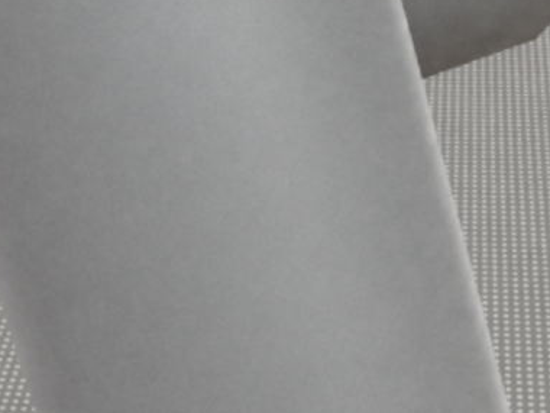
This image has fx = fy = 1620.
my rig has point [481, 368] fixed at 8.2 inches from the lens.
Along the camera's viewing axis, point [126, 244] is 7.4 inches out.
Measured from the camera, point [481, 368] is 8.2 inches away.
